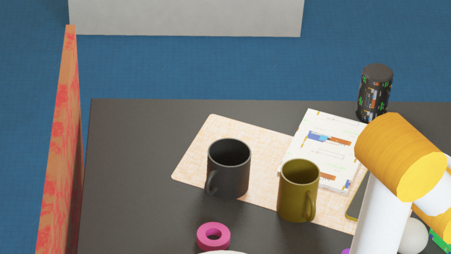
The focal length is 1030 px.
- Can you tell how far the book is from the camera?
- roughly 2.2 m
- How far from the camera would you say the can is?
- roughly 2.21 m
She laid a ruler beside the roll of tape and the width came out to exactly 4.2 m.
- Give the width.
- It looks closer to 0.06 m, so I'd double-check that 4.2 m.
